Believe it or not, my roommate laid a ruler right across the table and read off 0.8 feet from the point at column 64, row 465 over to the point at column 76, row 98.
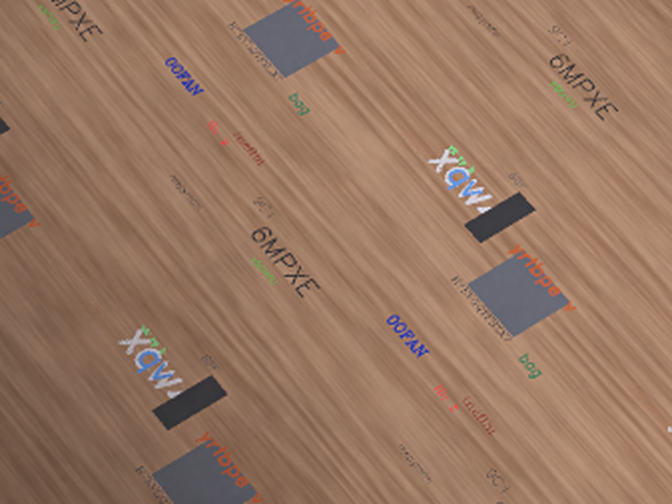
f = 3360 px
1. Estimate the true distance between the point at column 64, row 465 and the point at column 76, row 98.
0.8 feet
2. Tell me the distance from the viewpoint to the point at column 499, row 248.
6.2 feet
